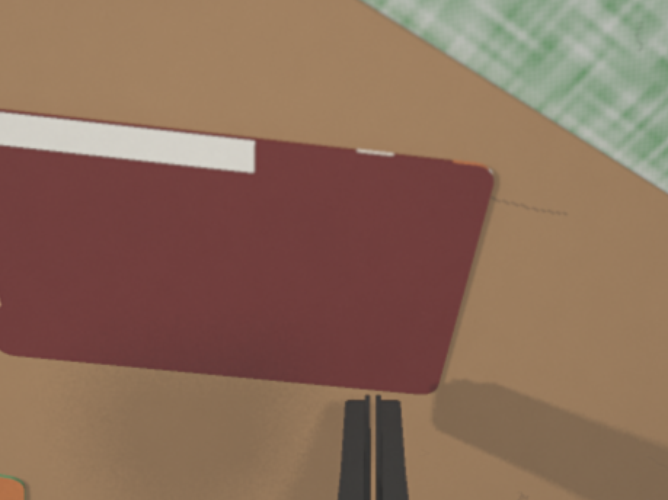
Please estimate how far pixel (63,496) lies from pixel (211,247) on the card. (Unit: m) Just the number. 0.09
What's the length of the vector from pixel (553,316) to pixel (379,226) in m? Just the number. 0.04
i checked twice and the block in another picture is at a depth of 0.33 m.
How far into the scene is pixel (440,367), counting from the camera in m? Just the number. 0.14
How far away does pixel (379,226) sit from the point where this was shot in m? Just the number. 0.12
